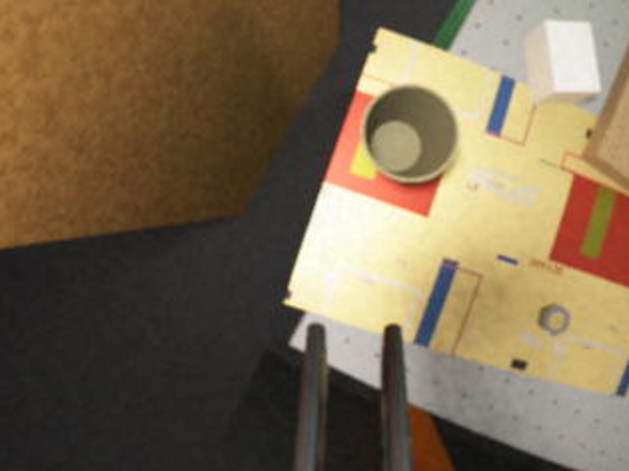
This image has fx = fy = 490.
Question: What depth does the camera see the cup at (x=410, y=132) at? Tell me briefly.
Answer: Estimated at 19.4 inches.

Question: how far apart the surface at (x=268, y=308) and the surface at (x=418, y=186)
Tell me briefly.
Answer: ~41.2 inches

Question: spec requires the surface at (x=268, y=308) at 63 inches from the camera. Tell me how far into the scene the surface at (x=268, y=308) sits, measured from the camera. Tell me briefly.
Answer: Roughly 58.2 inches from the viewpoint.

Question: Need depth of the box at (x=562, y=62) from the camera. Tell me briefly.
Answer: The depth is 16.4 inches.

